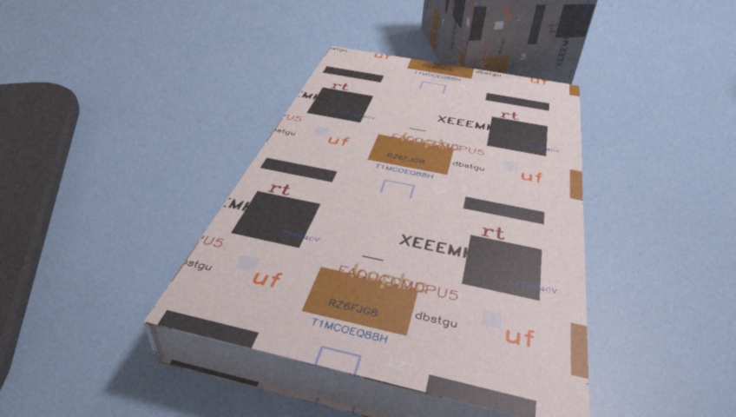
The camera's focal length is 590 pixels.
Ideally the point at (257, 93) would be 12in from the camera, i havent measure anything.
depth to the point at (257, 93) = 14in
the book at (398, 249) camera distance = 9in
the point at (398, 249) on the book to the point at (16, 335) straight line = 6in
